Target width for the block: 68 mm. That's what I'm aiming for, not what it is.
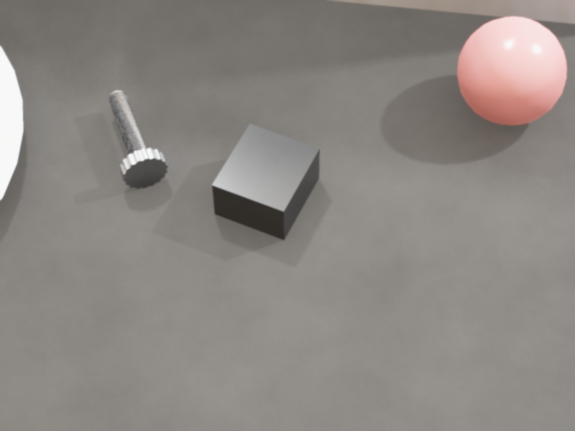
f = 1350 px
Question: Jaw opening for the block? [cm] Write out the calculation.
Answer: Depth ≈ 68.4 cm
Opposite edges: (224, 165), (307, 196)
Size in pixels = √((307 - 224)² + (196 - 165)²) = 89 px
Real size = depth · size in pixels / focal length = 68.4 · 89 / 1350 = 4.5 cm
